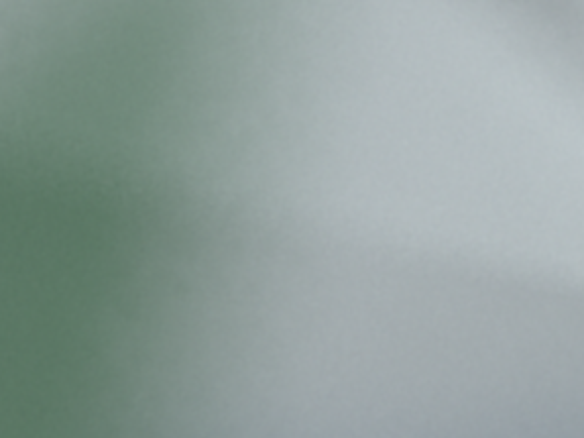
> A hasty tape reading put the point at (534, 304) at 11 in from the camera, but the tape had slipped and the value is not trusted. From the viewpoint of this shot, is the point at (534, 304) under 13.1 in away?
nope
